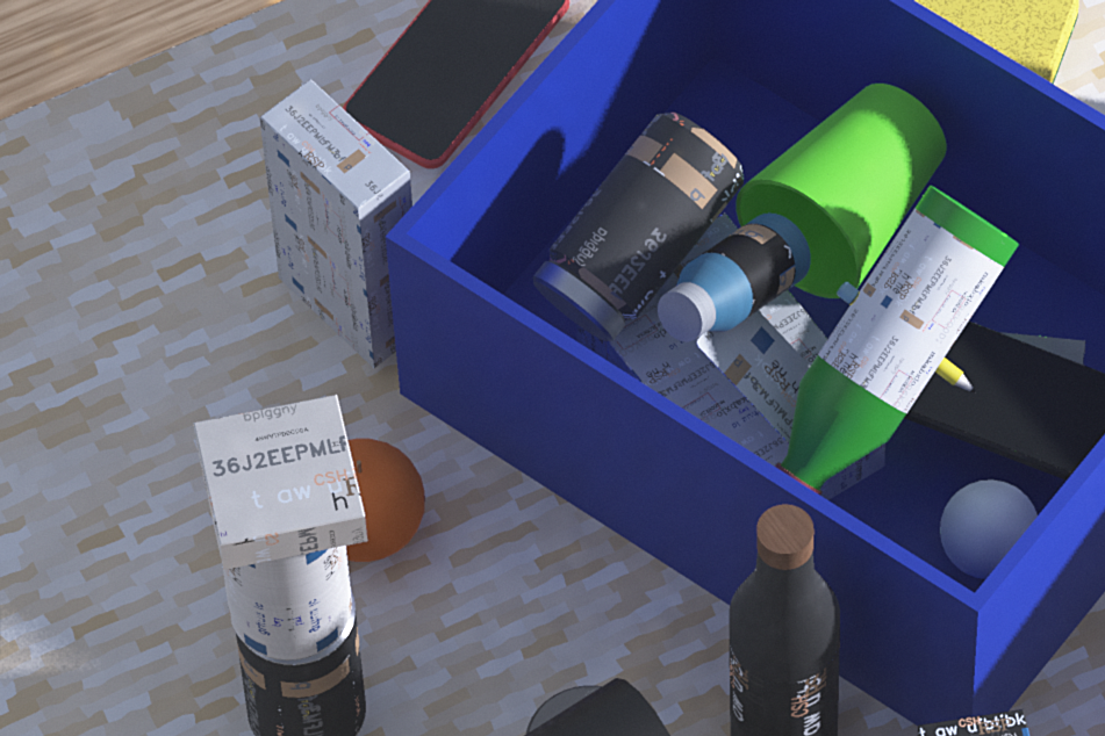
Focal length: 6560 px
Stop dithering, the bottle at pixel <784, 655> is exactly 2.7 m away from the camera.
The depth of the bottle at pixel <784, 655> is 2.7 m.
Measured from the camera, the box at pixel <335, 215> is 2.81 m away.
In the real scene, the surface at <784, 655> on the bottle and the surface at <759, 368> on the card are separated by 0.16 m, point to point.
